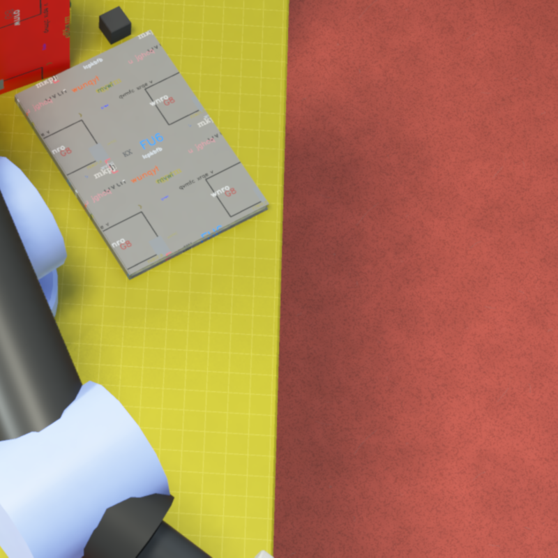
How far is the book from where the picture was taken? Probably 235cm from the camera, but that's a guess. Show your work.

True size ≈ 14.5 cm
Endpoints: (74, 194), (205, 111)
Size in pixels = √((205 − 74)² + (194 − 111)²) = 155 px
Focal length ≈ 2130 px
Depth = focal length × true size ÷ size in pixels = 2130 × 14.5 ÷ 155 = 199.3 cm
